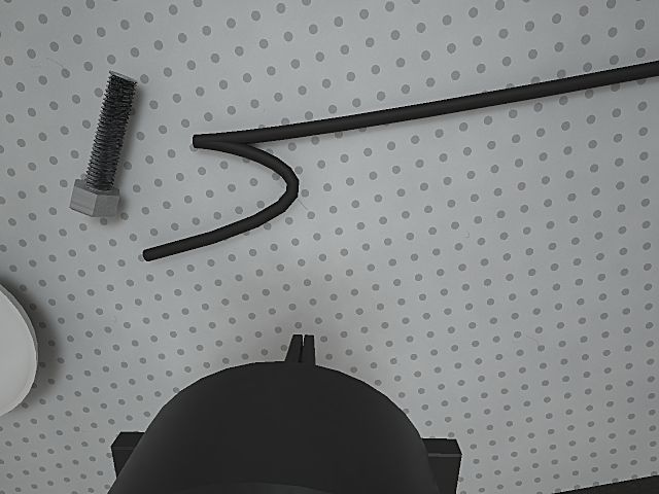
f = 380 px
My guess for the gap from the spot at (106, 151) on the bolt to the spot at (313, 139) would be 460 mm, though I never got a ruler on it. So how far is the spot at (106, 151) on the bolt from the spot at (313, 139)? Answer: About 95 mm
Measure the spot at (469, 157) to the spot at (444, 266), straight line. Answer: About 56 mm
